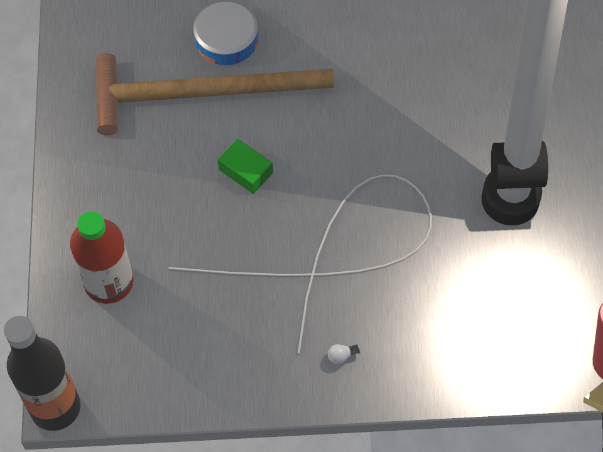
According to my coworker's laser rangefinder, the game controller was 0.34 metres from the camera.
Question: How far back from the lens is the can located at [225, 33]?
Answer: 1.88 metres

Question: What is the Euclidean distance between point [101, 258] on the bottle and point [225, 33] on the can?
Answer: 0.4 metres

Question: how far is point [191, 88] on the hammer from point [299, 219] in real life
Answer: 0.23 metres

